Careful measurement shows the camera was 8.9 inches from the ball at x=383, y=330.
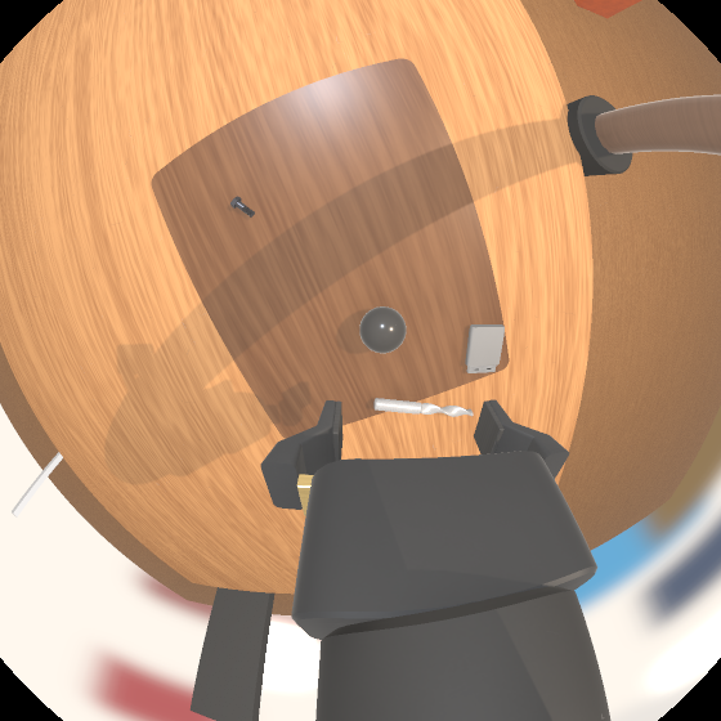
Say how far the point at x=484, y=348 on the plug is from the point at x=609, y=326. I get 63.6 inches.
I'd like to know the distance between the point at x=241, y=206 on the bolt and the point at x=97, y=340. I get 10.4 inches.
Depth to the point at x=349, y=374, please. 11.3 inches from the camera.
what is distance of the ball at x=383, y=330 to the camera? Based on your figure, 8.9 inches.
